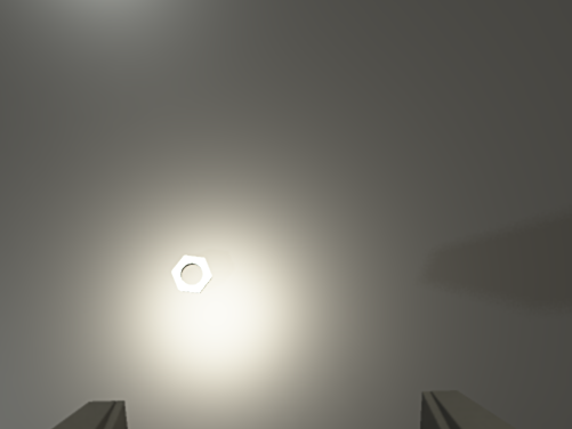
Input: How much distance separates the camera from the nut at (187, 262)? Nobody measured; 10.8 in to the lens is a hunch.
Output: Approx. 7.9 in.
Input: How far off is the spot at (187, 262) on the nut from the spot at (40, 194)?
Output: Approx. 2.5 in.
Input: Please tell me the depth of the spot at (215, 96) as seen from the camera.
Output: Approx. 8.8 in.
